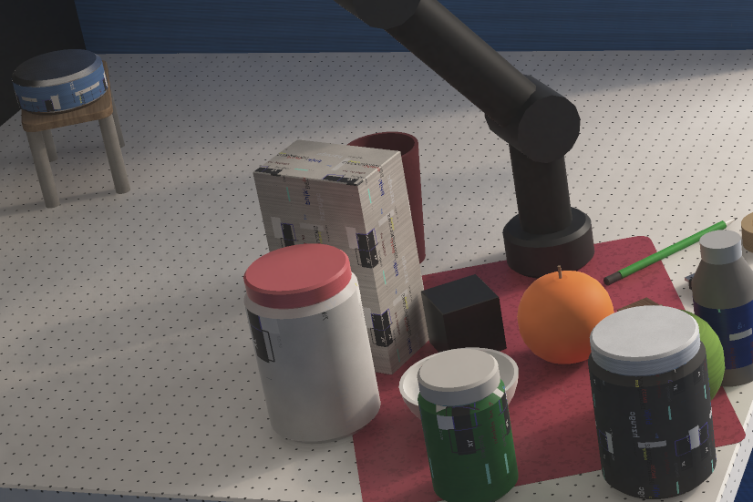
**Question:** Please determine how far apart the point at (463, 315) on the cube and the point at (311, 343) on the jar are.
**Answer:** 15 cm.

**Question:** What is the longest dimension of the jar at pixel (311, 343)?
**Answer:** 15 cm.

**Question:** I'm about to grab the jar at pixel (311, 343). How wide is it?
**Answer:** 8 cm.

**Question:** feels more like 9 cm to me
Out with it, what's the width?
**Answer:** 8 cm.

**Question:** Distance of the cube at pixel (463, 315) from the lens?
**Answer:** 158 cm.

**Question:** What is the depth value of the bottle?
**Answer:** 149 cm.

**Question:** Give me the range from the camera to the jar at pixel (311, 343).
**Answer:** 147 cm.

